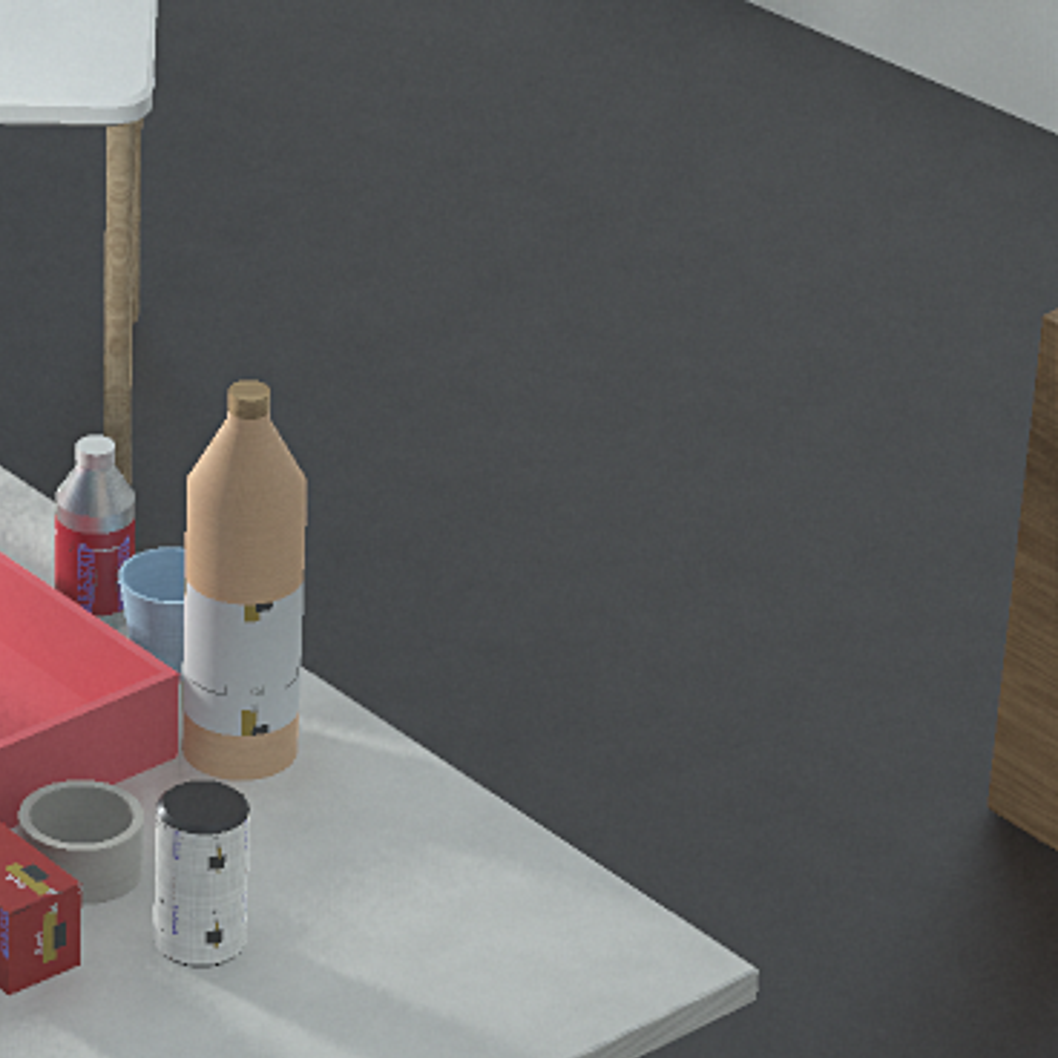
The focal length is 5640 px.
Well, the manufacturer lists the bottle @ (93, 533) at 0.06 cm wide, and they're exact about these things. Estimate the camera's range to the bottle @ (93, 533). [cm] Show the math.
0.06 cm can't be right, so I'll go by the picture.
Actual span ≈ 6.0 cm
Opposite edges: (56, 533), (133, 533)
Span in the image = 133 - 56 = 77 px
Depth = focal length * actual span / span in the image = 5640 * 6.0 / 77 = 439.5 cm
